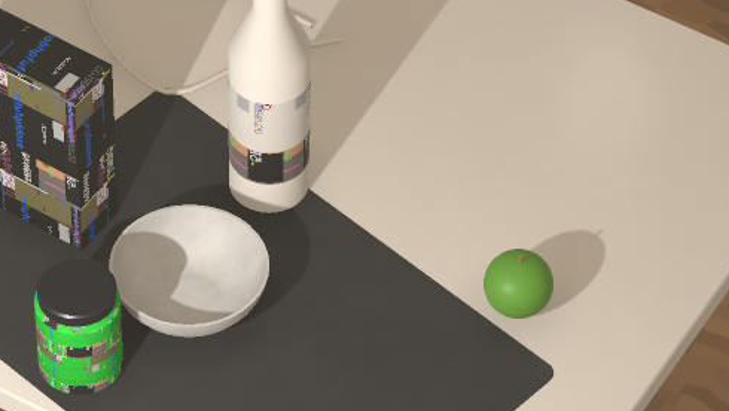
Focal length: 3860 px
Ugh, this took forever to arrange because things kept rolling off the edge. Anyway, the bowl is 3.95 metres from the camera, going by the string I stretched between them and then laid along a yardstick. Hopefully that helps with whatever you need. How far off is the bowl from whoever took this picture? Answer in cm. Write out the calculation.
Distance = 395.0 cm (from the question)
So the depth is 395.0 cm.
